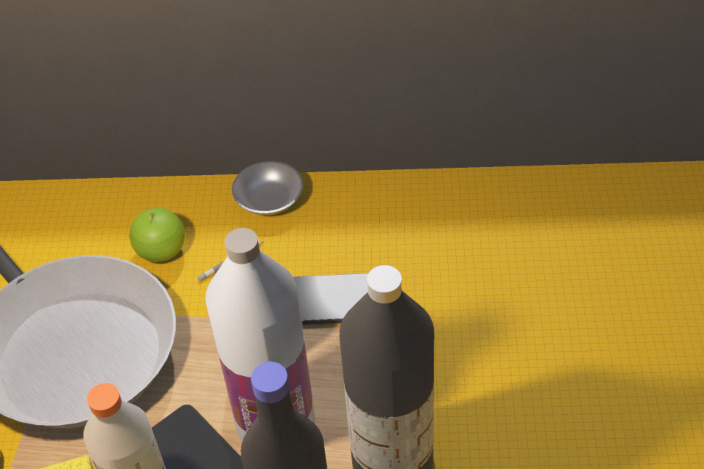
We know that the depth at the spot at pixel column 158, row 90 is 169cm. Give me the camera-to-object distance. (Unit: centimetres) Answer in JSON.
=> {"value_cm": 169}
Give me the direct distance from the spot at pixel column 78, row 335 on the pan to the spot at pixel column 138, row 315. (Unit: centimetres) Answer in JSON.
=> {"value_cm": 7}
